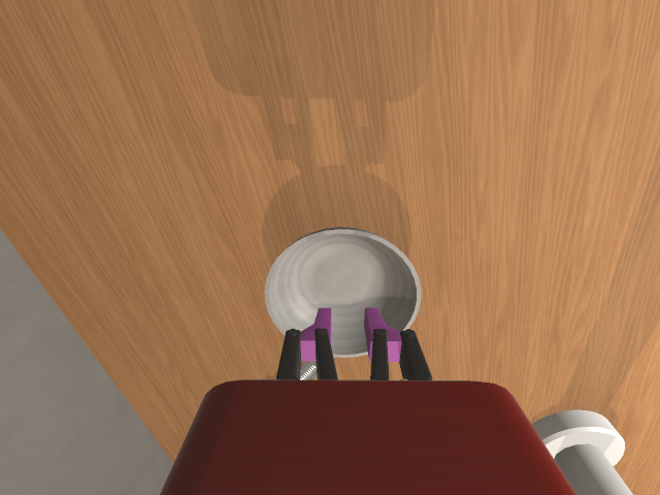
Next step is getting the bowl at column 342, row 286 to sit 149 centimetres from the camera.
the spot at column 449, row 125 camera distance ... 19 centimetres
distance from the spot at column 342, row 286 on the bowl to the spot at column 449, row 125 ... 14 centimetres
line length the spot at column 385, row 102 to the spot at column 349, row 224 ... 8 centimetres
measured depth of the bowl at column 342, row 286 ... 24 centimetres
